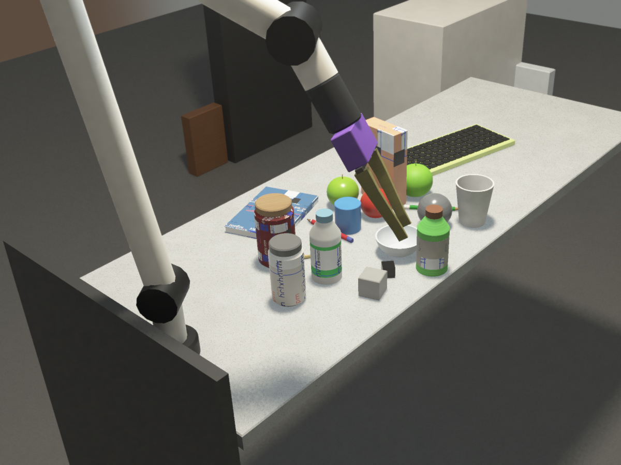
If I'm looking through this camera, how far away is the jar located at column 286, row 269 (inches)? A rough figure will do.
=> Its depth is about 50 inches.
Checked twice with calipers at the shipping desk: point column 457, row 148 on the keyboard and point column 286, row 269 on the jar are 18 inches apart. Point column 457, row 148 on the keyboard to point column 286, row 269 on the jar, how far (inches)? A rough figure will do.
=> 18 inches
